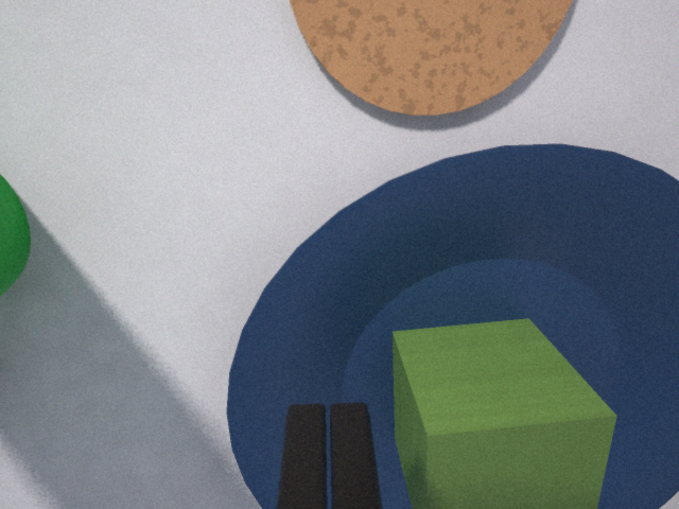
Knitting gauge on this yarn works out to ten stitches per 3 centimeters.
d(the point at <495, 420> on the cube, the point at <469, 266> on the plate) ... 6 centimeters
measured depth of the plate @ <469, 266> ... 17 centimeters
